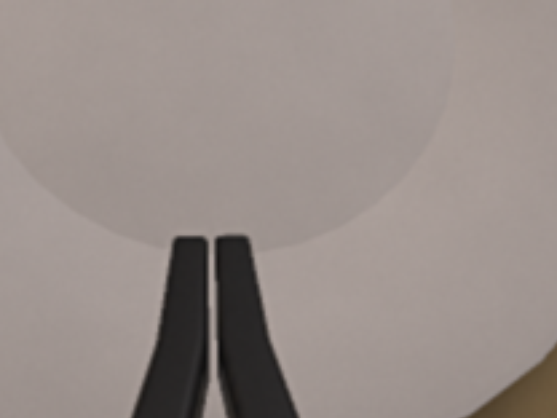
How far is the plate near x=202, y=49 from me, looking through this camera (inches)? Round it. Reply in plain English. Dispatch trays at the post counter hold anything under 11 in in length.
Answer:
9 in.
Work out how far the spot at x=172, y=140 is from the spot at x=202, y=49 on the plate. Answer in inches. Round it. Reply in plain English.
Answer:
Looks like 1 in.
